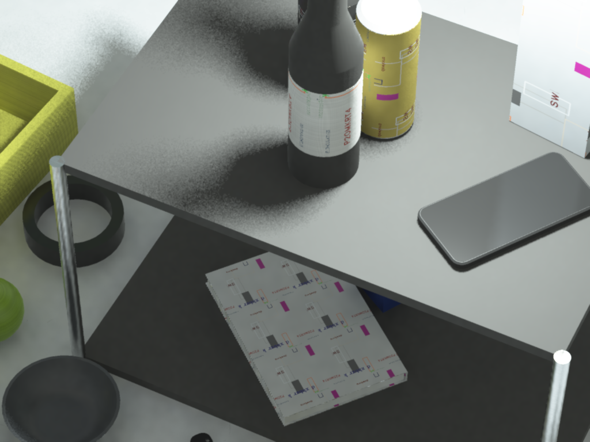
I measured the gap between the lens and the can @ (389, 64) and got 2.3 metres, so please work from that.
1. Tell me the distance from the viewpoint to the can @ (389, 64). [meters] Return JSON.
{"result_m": 2.3}
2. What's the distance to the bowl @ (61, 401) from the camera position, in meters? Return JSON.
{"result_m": 2.6}
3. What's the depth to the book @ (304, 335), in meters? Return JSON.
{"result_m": 2.63}
